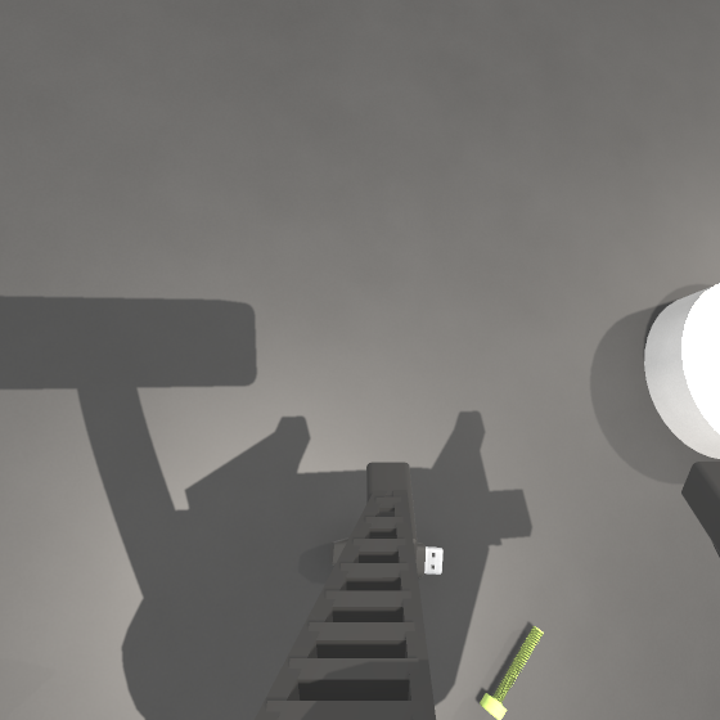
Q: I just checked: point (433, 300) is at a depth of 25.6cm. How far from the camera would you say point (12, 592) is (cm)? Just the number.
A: 19.5
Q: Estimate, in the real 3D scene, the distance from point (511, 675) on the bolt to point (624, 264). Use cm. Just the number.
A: 19.7
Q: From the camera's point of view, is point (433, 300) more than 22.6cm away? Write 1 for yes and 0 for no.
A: 1
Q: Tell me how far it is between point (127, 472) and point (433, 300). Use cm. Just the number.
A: 14.4
